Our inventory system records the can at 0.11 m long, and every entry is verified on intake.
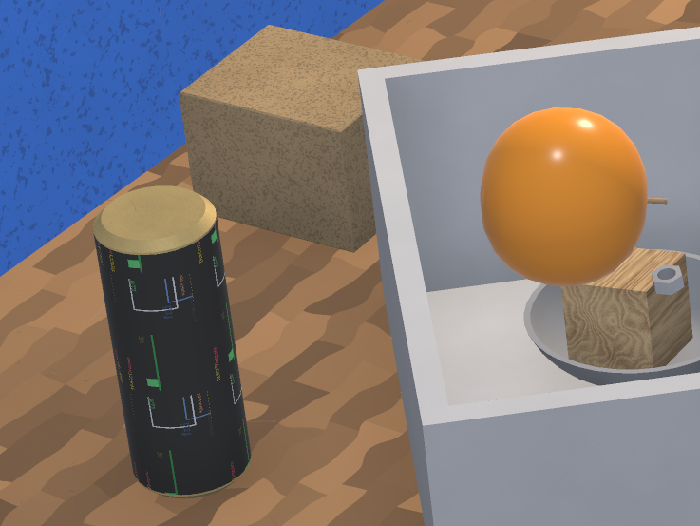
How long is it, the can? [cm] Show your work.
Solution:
Actual span = 11.0 cm, as given
So the length is 11.0 cm.
